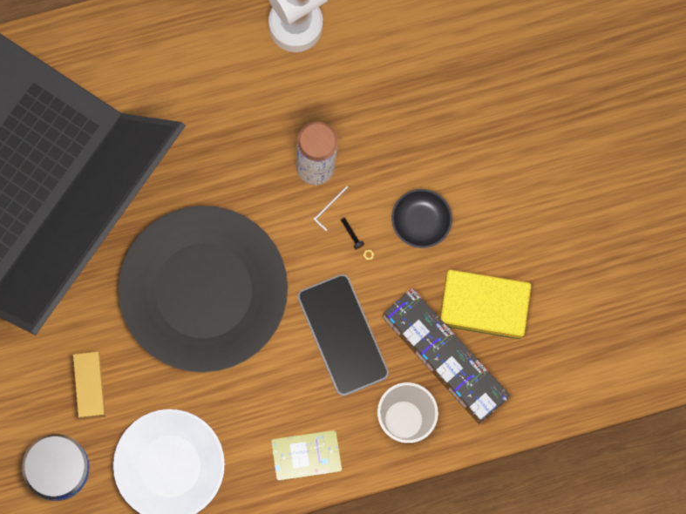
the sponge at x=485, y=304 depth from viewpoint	2.4 m
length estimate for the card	0.09 m
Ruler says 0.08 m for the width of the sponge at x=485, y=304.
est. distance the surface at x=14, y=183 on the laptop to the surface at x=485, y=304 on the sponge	0.69 m
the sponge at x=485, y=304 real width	0.08 m
